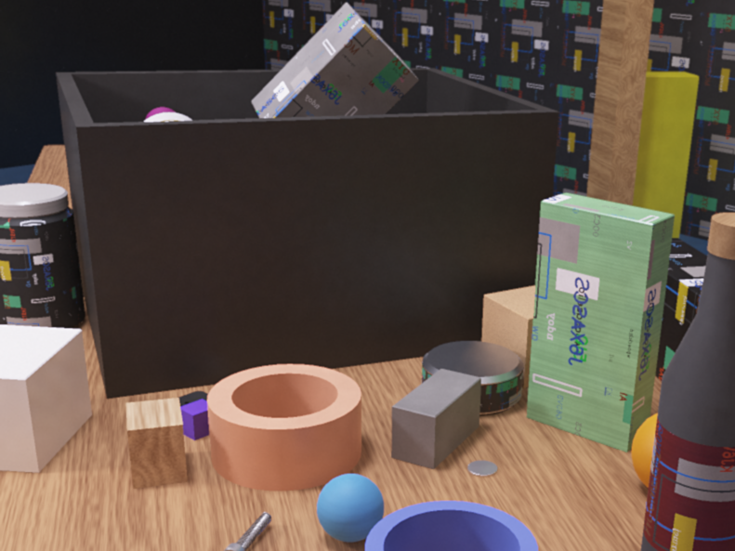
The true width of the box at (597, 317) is 98 millimeters.
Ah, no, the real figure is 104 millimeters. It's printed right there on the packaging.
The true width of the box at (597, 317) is 104 millimeters.
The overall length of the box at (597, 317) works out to 196 millimeters.
